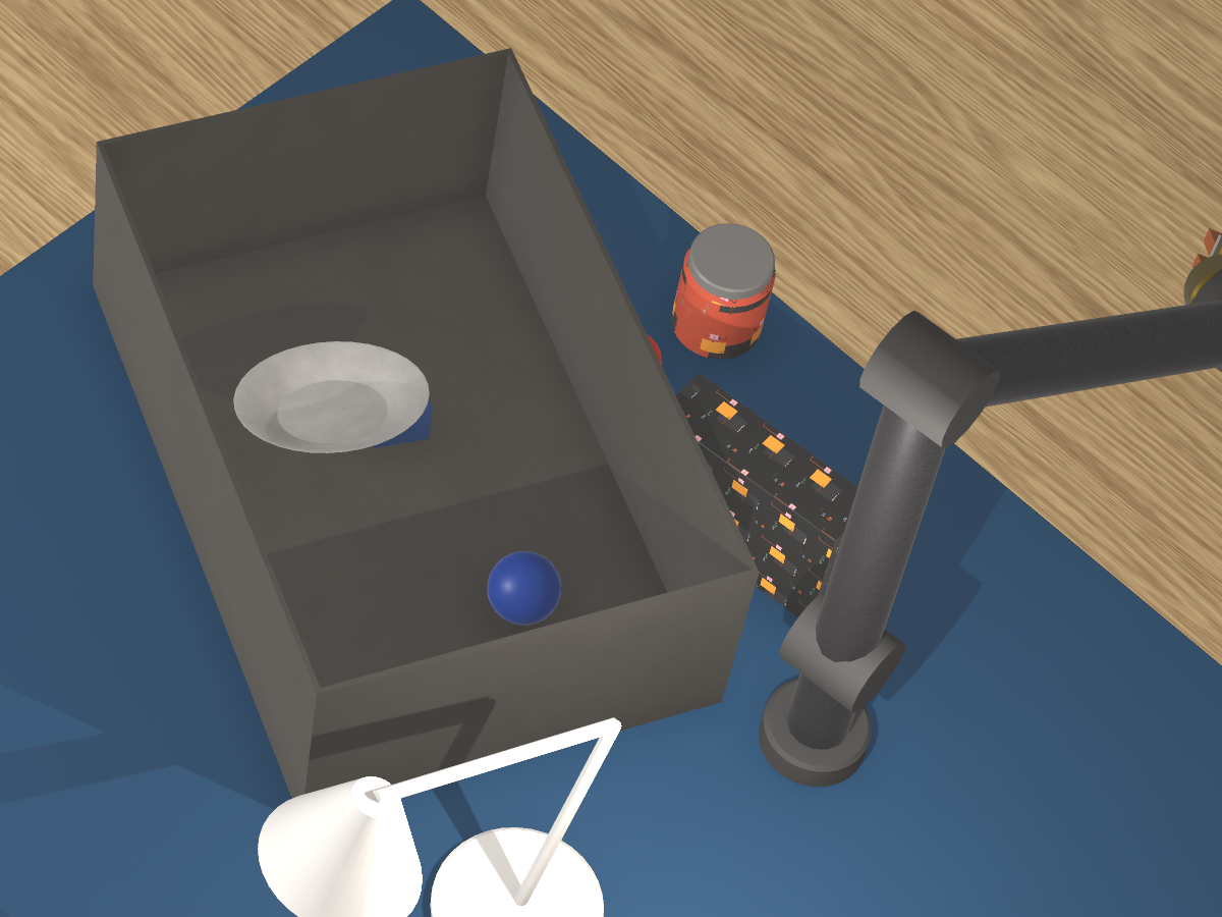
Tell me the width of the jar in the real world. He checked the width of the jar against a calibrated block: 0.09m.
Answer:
0.09m
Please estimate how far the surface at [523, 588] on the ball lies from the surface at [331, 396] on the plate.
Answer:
Approx. 0.28m
